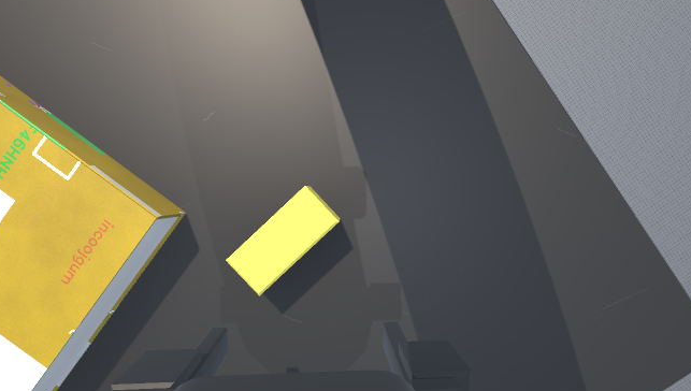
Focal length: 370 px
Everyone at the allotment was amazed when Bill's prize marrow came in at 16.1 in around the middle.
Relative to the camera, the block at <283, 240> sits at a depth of 7.2 in.
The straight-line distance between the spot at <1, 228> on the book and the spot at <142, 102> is 3.7 in.
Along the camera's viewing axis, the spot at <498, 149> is 8.3 in out.
